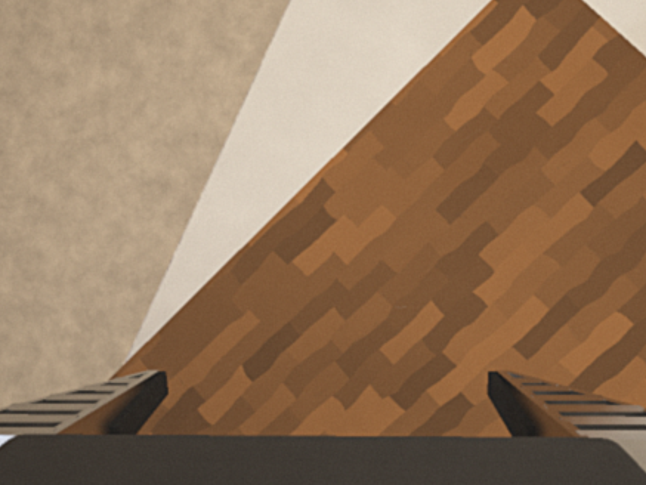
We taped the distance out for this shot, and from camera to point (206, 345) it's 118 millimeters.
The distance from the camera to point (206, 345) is 118 millimeters.
